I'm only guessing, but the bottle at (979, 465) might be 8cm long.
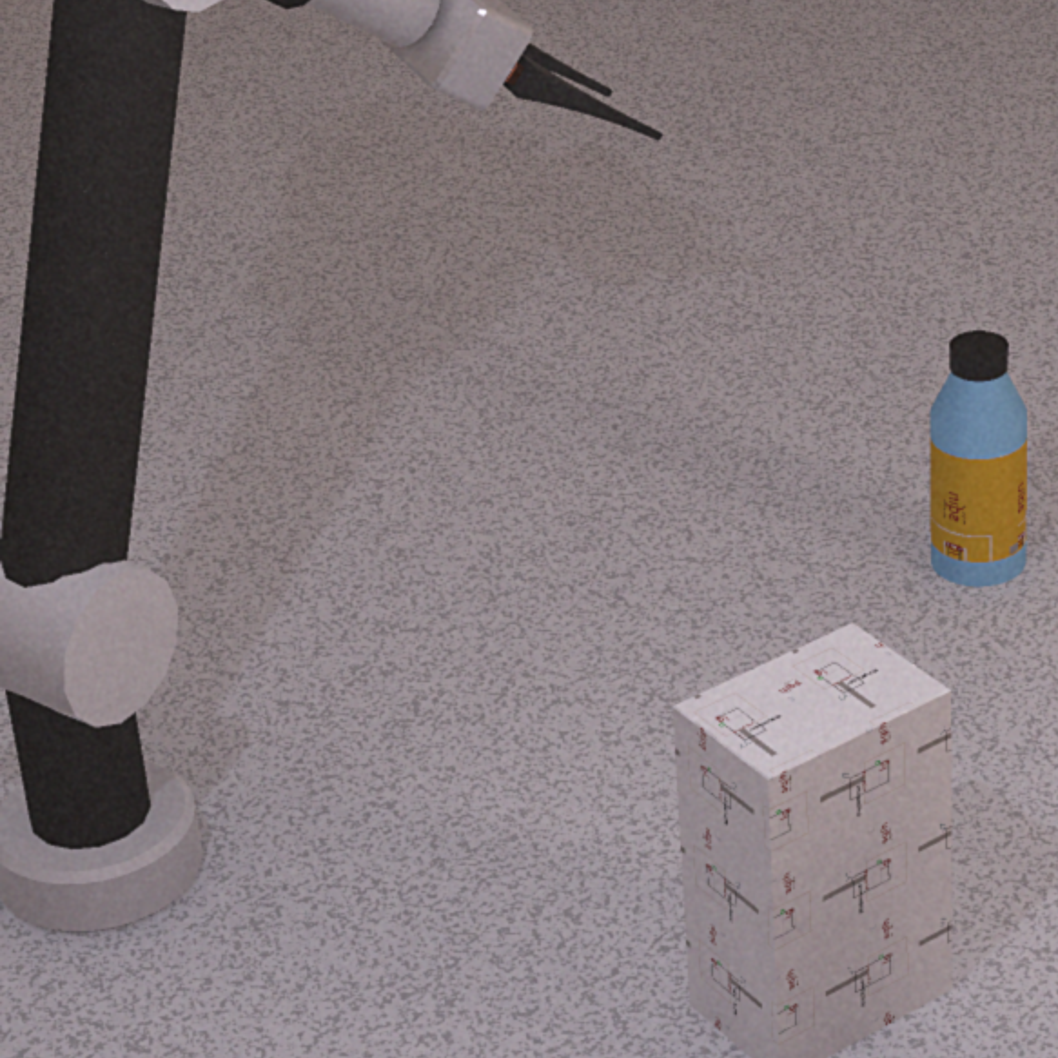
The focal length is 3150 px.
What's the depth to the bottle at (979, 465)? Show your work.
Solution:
Physical span ≈ 13.6 cm
Edge pixels: (978, 331), (978, 585)
Span in the image = 585 − 331 = 254 px
Distance = focal length × physical span / span in the image = 3150 × 13.6 / 254 = 168.7 cm
